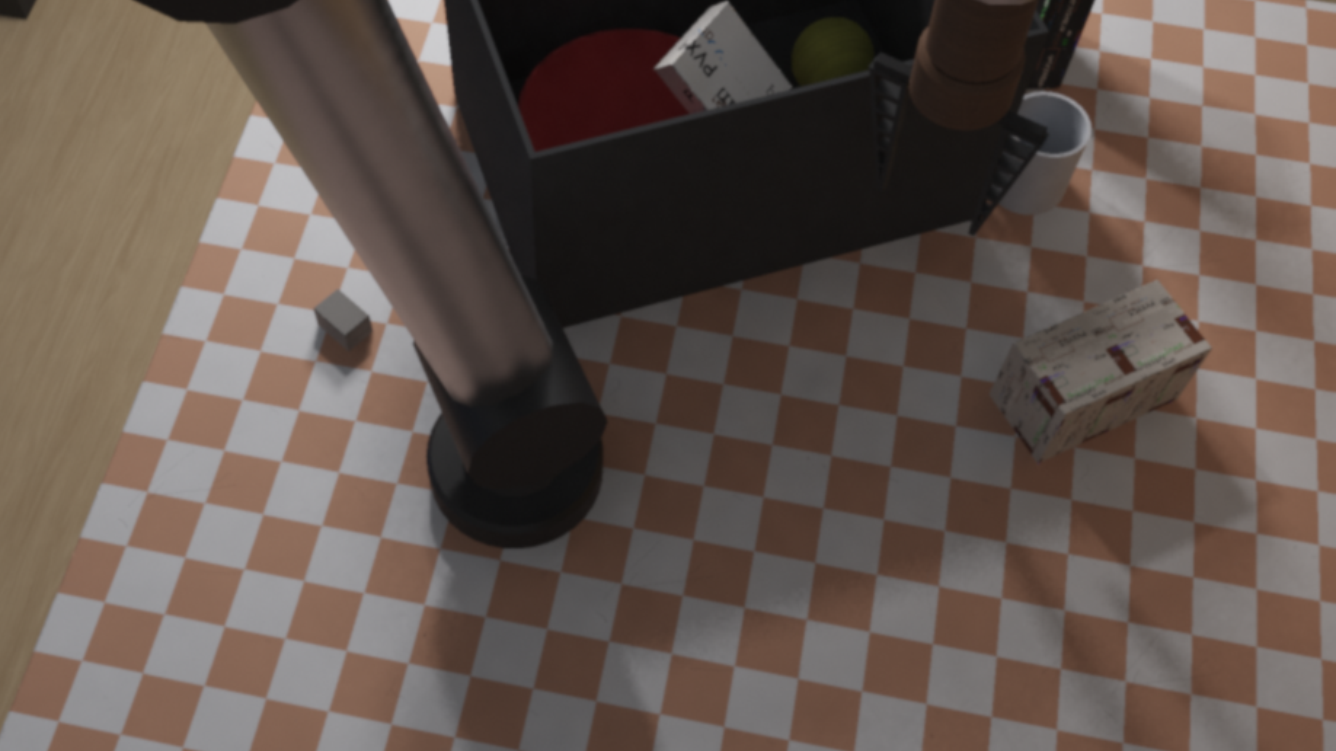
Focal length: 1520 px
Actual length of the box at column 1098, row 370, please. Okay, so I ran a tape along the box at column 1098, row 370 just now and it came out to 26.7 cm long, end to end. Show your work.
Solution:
True size = 26.7 cm, as given
There's nothing to calculate: the length is 26.7 cm.
